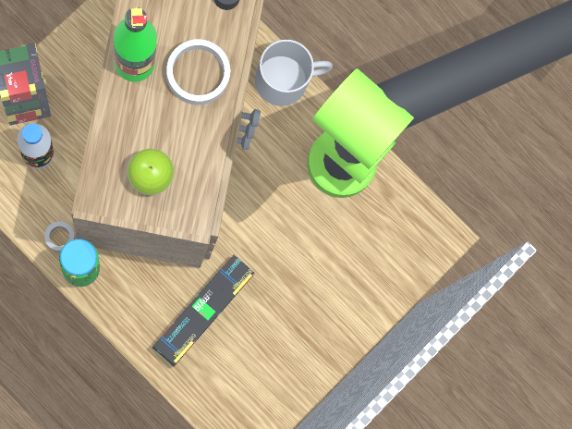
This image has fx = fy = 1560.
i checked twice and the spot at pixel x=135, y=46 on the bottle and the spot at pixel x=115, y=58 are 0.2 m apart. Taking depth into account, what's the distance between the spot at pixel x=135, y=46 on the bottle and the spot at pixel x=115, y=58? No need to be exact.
0.2 m

